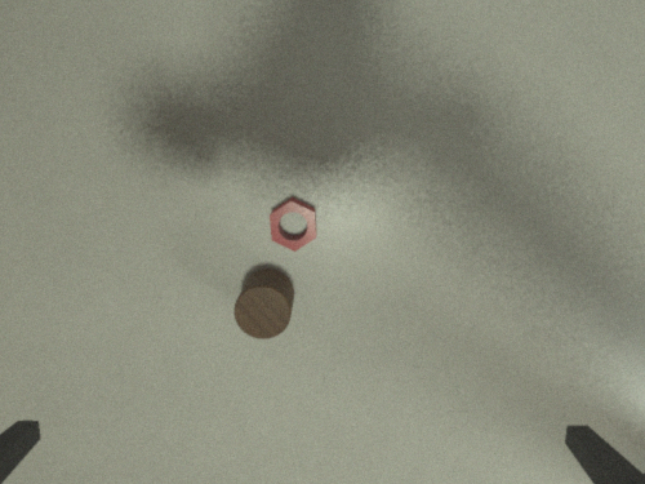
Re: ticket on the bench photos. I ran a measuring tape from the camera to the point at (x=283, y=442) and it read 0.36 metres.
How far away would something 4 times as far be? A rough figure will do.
1.44 metres
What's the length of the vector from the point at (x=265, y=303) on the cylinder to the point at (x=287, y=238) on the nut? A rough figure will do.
0.04 metres
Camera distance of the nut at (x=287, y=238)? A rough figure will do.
0.32 metres
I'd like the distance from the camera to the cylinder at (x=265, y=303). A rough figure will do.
0.3 metres
